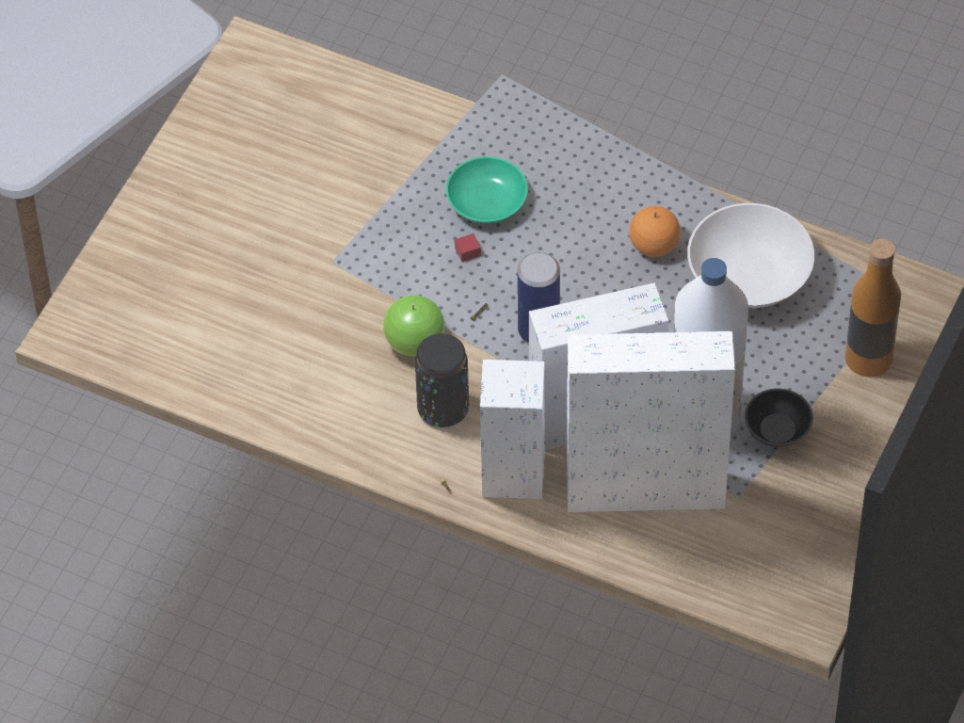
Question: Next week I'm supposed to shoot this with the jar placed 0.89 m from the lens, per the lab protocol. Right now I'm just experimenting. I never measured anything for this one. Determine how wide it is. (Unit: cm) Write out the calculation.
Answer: Distance from the camera ≈ 469.8 cm
Opposite edges: (416, 380), (468, 380)
Span in the image = 468 - 416 = 52 px
Focal length ≈ 3830 px
Physical span = distance from the camera * span in the image / focal length = 469.8 * 52 / 3830 = 6.4 cm
